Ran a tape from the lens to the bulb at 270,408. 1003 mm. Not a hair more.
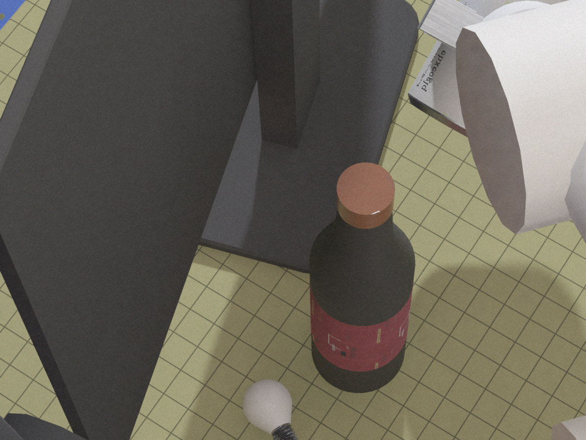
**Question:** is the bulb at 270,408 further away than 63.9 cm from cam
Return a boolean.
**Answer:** True

